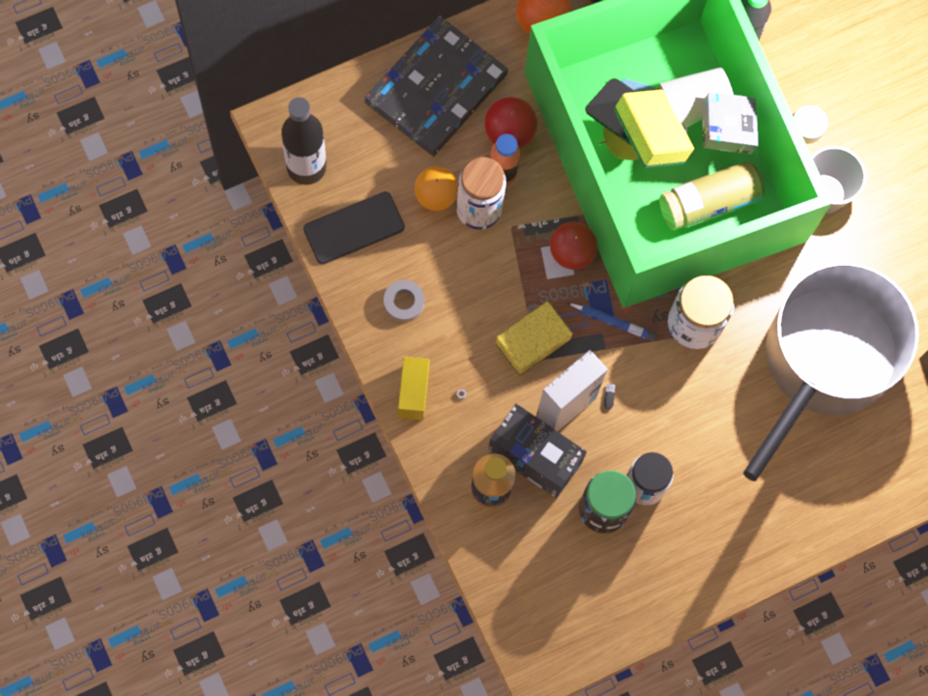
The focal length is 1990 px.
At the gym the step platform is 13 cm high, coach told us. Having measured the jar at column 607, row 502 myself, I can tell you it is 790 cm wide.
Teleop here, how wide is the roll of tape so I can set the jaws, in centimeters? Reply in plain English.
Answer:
About 6 cm across.
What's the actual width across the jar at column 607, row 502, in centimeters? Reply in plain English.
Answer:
That 790 cm doesn't fit this picture. I'd estimate 7 cm.
